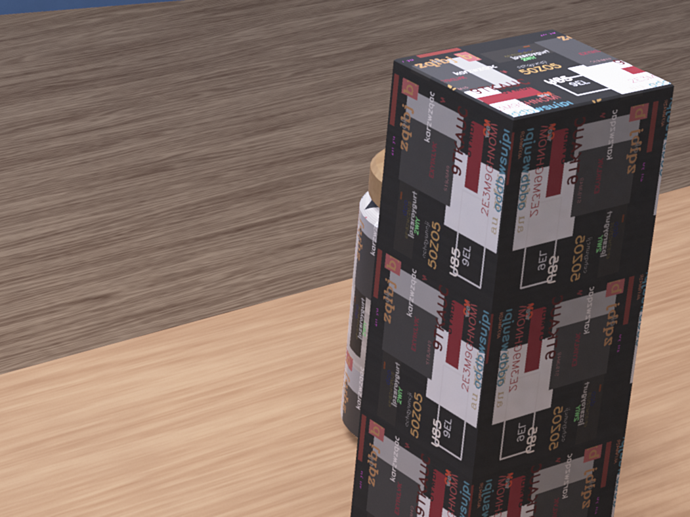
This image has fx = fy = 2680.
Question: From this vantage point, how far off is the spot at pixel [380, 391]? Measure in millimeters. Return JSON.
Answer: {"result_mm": 1018}

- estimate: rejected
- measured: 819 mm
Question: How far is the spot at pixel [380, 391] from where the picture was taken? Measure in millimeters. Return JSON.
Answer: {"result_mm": 819}

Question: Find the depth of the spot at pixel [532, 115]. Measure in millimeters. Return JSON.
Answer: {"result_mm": 750}

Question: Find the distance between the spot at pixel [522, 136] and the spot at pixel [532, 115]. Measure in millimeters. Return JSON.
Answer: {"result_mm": 6}

